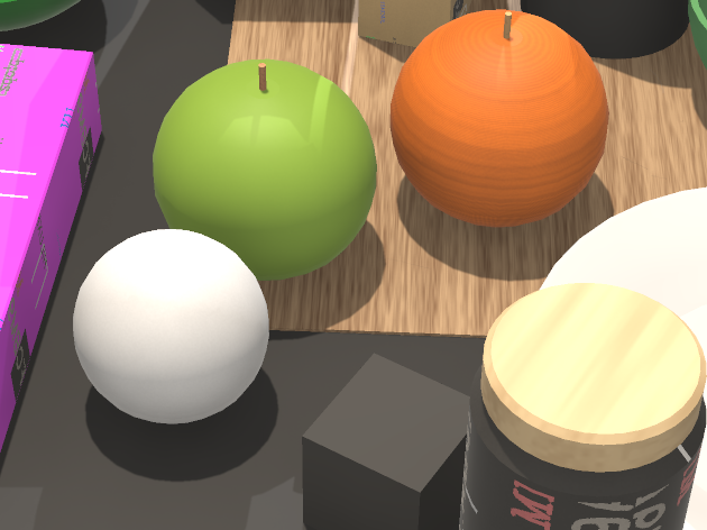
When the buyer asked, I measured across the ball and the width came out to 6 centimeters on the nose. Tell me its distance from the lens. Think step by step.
Physical size = 6.0 cm (from the question)
Opposite edges: (73, 326), (268, 326)
Apparent size = 268 − 73 = 195 px
Focal length ≈ 1890 px
Depth = focal length × physical size / apparent size = 1890 × 6.0 / 195 = 58.2 cm
